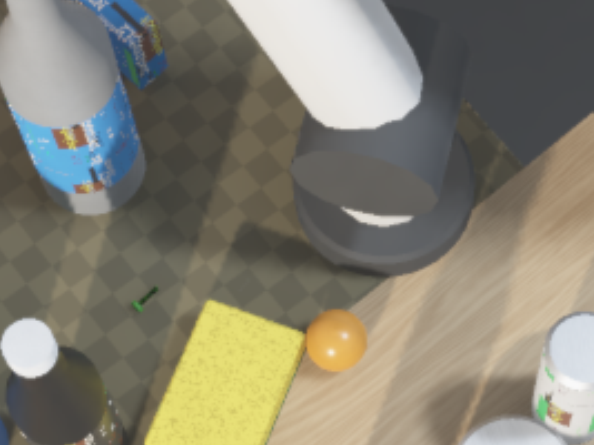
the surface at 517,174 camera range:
144.7 cm
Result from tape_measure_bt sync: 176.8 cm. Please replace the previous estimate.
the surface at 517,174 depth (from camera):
176.8 cm
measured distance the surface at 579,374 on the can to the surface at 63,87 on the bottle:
45.3 cm
